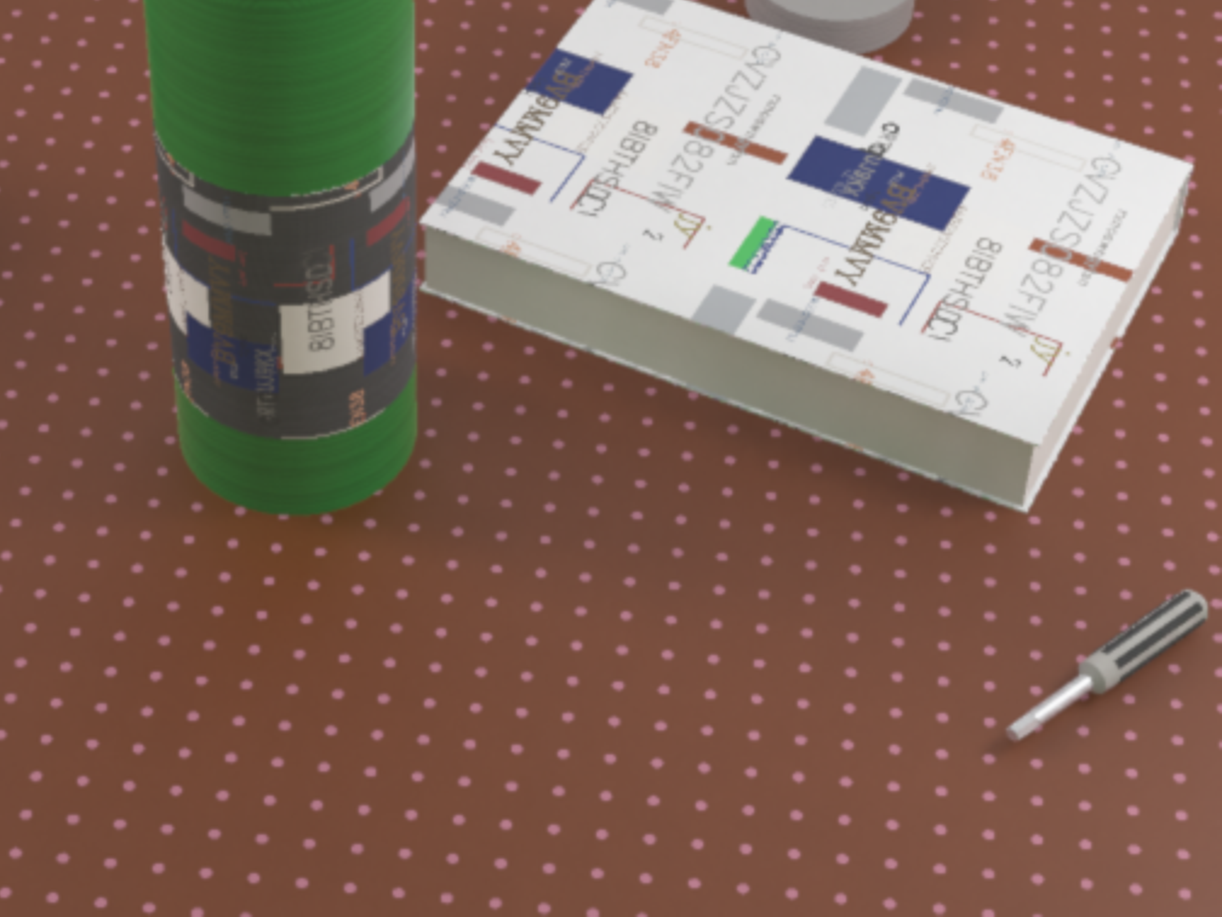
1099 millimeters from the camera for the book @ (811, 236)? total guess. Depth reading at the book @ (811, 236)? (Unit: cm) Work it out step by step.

Physical size ~ 25.0 cm
Edge pixels: (506, 116), (1115, 341)
Apparent size = sqrt((1115 - 506)**2 + (341 - 116)**2) = 649 px
Focal length ~ 3210 px
Distance from the camera = focal length * physical size / apparent size = 3210 * 25.0 / 649 = 123.7 cm
